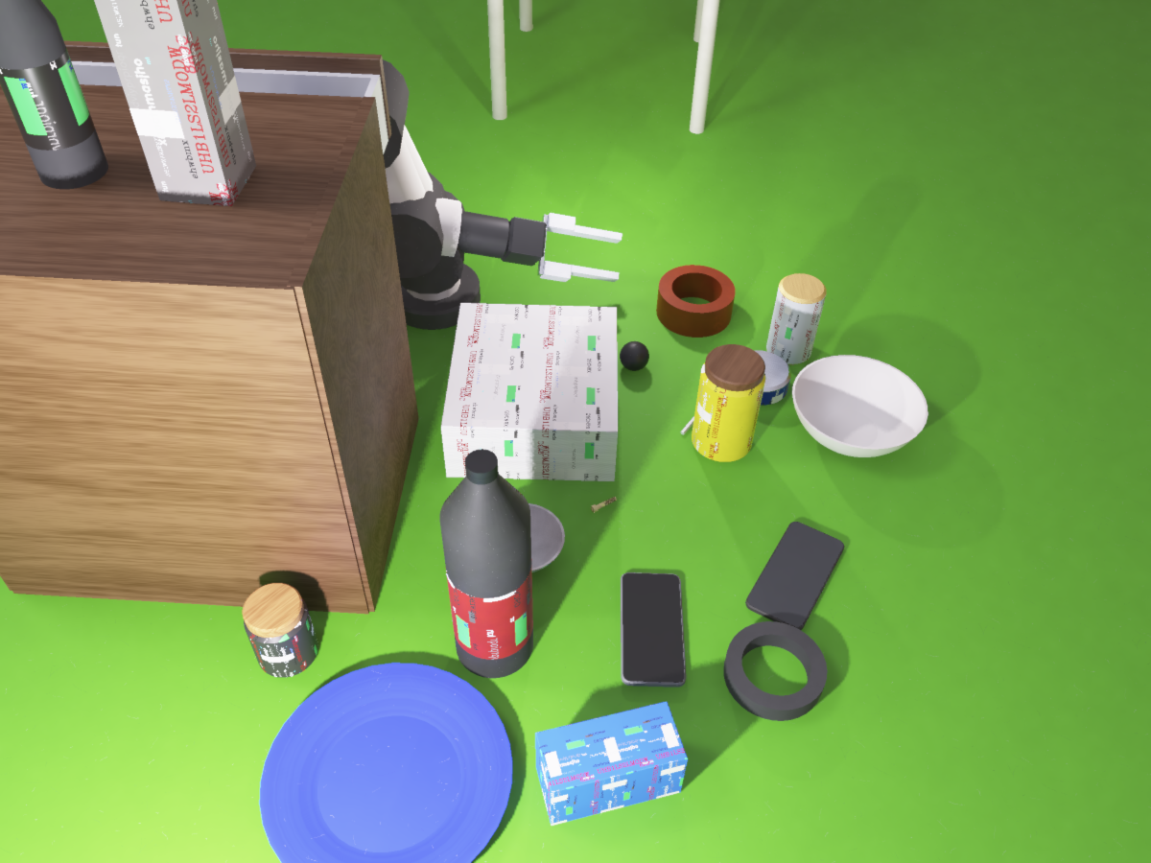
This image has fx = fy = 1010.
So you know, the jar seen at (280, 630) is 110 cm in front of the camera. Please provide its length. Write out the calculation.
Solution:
Distance ~ 110.0 cm (from the question)
Endpoints: (264, 585), (294, 674)
Apparent size = sqrt((294 - 264)**2 + (674 - 585)**2) = 94 px
Physical size = distance * apparent size / focal length = 110.0 * 94 / 1010 = 10.2 cm
